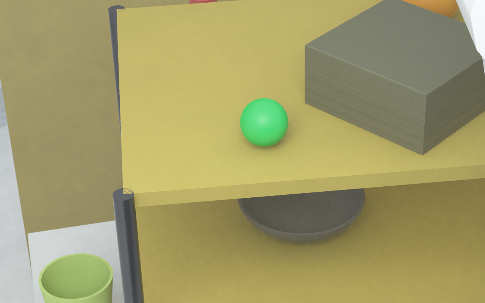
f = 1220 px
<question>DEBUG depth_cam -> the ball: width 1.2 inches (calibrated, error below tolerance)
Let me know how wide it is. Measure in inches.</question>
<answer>1.2 inches wide.</answer>
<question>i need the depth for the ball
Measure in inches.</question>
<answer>Depth: 30.2 inches.</answer>
